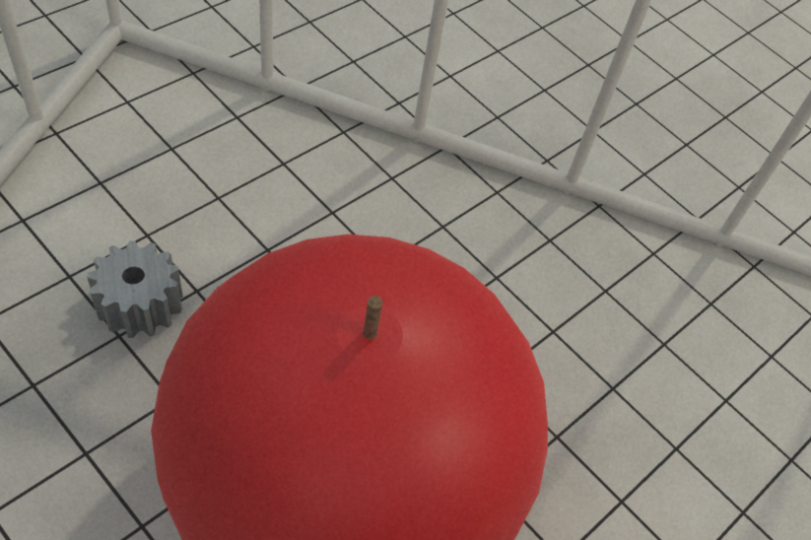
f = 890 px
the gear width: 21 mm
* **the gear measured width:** 21 mm.
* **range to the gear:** 223 mm.
